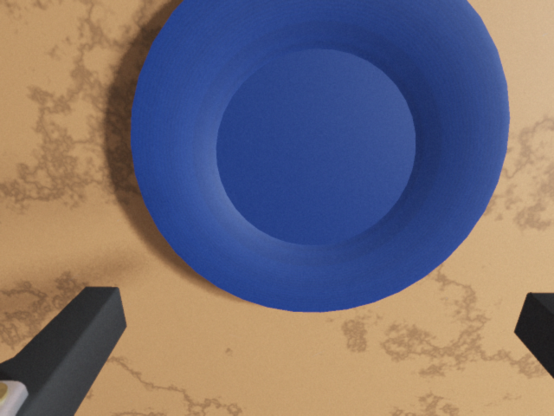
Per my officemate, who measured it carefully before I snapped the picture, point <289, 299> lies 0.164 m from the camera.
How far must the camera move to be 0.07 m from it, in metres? 0.094
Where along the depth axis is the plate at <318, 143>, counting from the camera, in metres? 0.143
